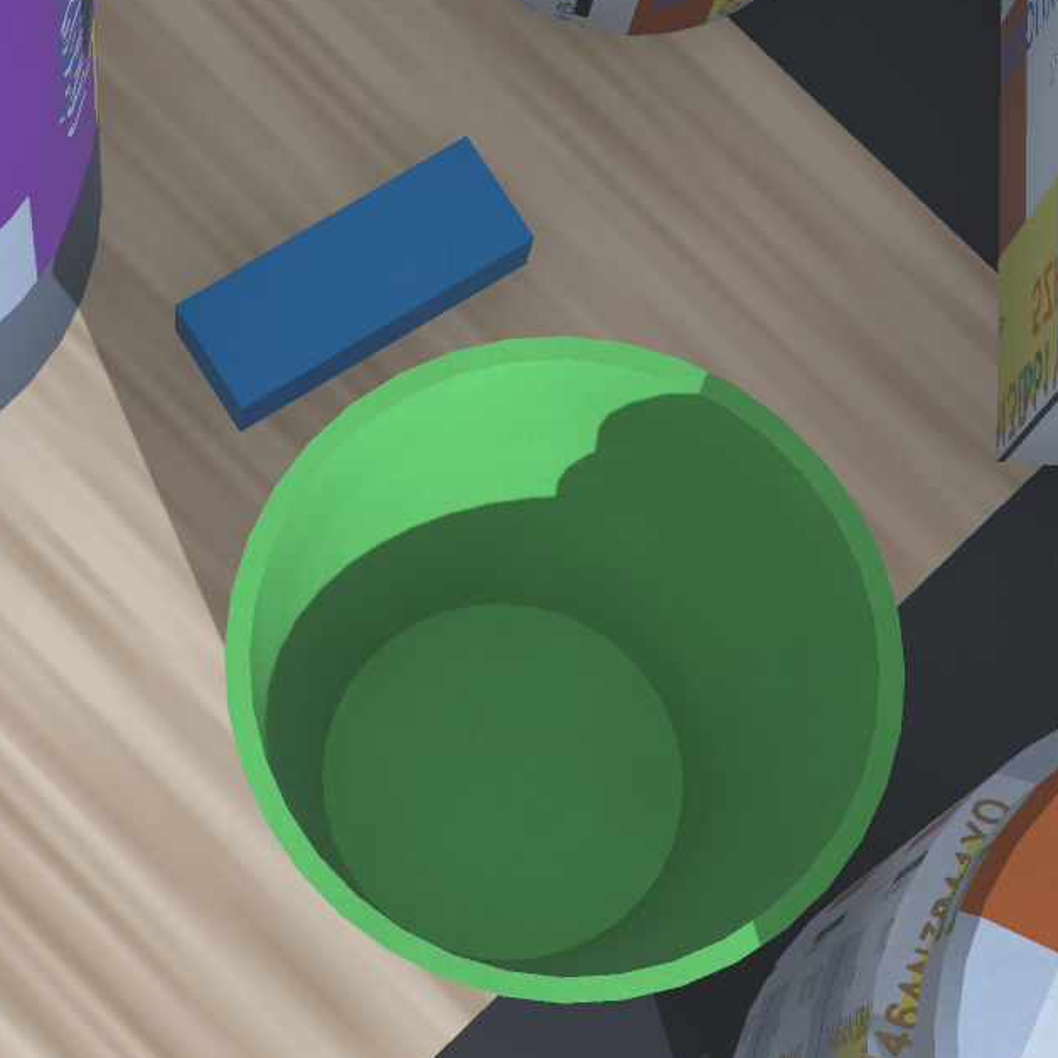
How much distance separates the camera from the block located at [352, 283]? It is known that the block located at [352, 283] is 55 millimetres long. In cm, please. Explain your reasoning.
Real size: about 5.5 cm (your figure)
Edge pixels: (202, 372), (505, 193)
Apparent size = sqrt((505 - 202)^2 + (372 - 193)^2) = 352 px
Focal length: about 3670 px
Distance = focal length * real size / apparent size = 3670 * 5.5 / 352 = 57.3 cm
